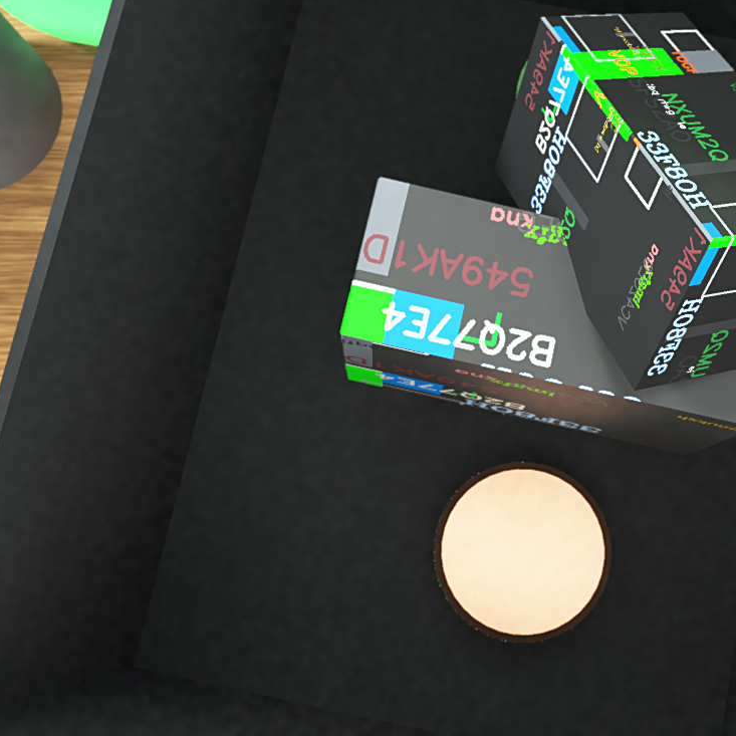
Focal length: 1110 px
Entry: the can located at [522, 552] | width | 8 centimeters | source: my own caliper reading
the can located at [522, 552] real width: 8 centimeters
